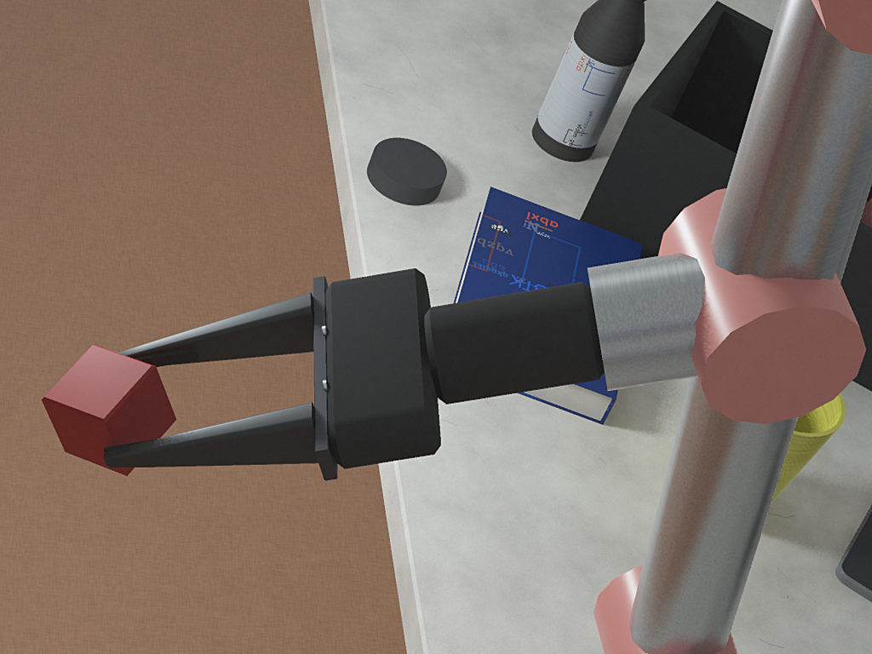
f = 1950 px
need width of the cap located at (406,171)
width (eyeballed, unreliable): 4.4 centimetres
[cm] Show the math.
Distance ≈ 145.9 cm
Endpoints: (371, 157), (442, 186)
Span in pixels = sqrt((442 - 371)^2 + (186 - 157)^2) = 77 px
True span = distance * span in pixels / focal length = 145.9 * 77 / 1950 = 5.8 cm
